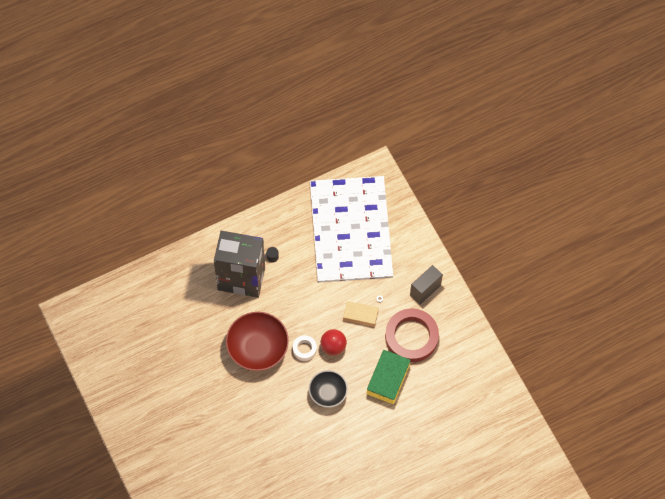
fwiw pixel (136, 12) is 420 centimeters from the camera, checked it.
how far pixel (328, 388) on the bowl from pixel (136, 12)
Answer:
142 centimeters.
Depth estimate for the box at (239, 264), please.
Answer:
306 centimeters.
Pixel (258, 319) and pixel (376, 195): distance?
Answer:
32 centimeters.
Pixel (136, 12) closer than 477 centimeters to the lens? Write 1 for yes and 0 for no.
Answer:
1
